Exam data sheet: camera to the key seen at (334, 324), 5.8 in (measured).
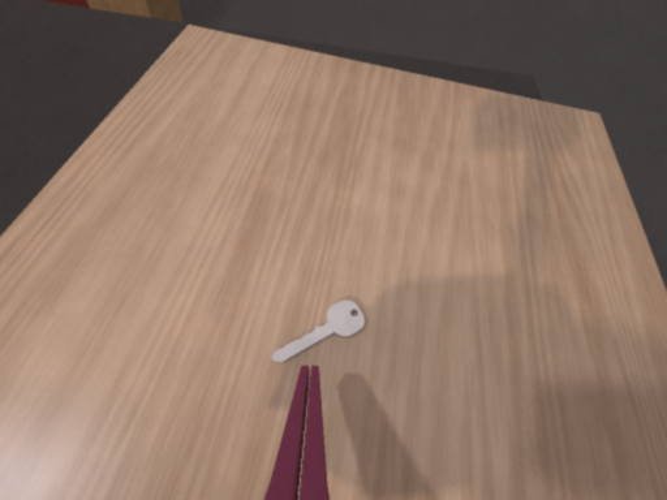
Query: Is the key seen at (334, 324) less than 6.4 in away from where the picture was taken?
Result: Yes
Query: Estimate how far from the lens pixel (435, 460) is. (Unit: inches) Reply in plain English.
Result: The camera is 5 in from pixel (435, 460).
